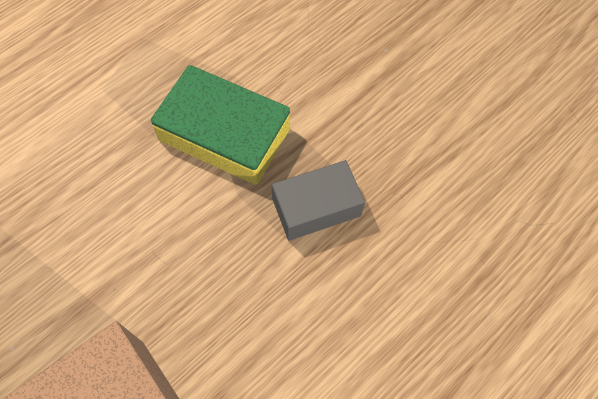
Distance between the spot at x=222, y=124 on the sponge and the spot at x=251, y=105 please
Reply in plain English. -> It's about 2.7cm.
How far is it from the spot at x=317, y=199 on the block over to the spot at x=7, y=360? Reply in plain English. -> They're about 23.6cm apart.
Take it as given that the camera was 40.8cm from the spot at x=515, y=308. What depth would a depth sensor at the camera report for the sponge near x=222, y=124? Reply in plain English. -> That's 42.9cm.
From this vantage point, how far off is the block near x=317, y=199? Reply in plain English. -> 40.9cm from the camera.
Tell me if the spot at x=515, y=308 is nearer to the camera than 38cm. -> no
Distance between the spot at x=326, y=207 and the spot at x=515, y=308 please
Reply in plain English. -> I get 15.2cm.
